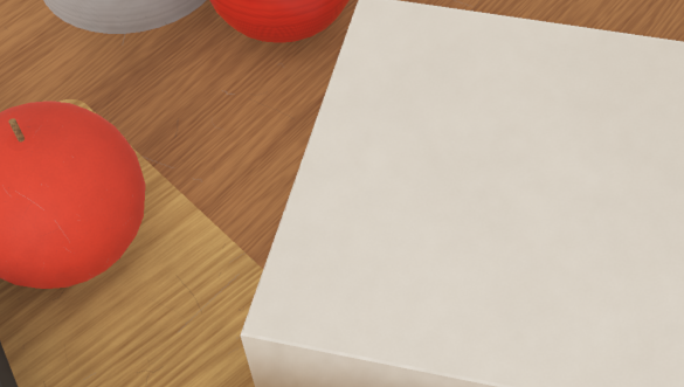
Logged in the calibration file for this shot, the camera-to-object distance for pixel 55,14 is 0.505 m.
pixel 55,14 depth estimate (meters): 0.505
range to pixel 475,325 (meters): 0.325
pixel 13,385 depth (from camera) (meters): 0.371
